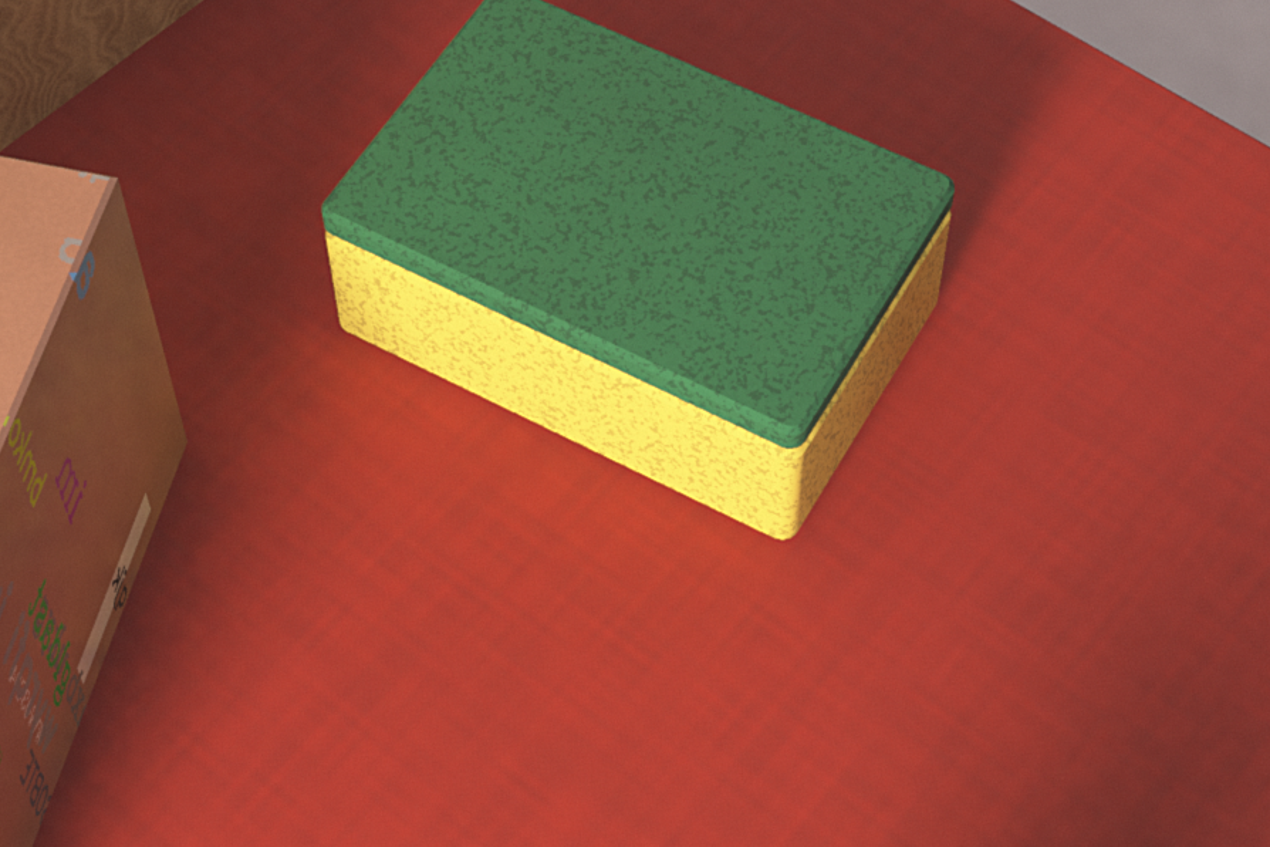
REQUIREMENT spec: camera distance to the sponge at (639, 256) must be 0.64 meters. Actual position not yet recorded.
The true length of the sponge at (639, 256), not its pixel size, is 0.093 meters.
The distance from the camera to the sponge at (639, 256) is 0.424 meters.
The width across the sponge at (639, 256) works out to 0.064 meters.
